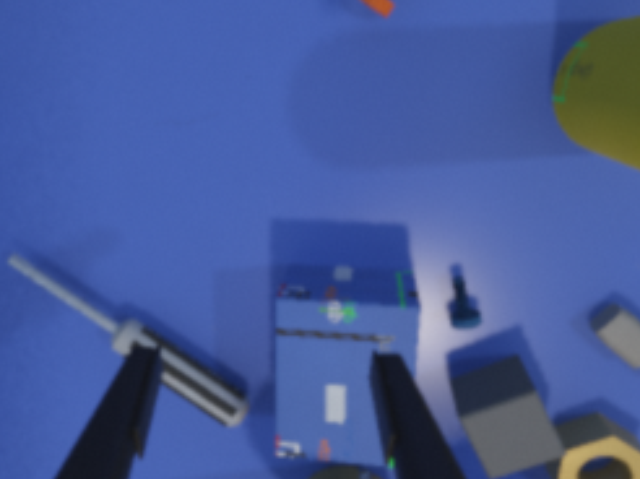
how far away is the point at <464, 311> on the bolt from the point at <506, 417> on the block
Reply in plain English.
Close to 4.9 cm.
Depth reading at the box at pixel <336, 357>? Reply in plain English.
About 24.8 cm.
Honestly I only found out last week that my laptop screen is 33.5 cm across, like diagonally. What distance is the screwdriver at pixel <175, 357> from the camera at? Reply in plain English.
The depth is 28.9 cm.
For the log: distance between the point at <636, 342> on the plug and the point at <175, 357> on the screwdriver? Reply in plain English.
Around 21.2 cm.
